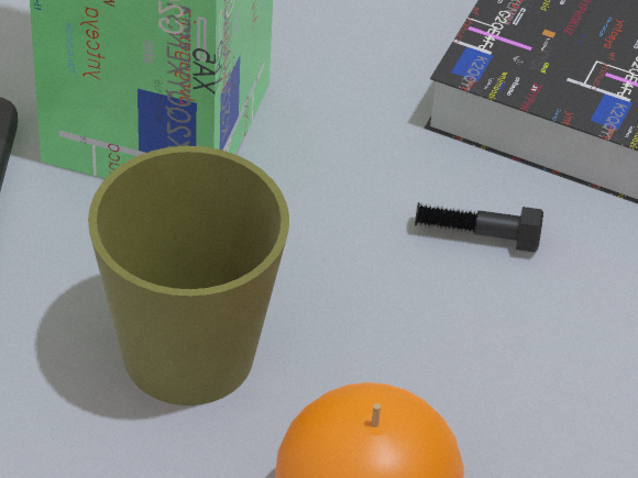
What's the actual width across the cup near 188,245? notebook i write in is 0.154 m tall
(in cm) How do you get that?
Depth ≈ 79.3 cm
Edge pixels: (94, 249), (269, 296)
Apparent size = √((269 - 94)² + (296 - 249)²) = 181 px
Focal length ≈ 2260 px
True size = depth · apparent size / focal length = 79.3 · 181 / 2260 = 6.4 cm
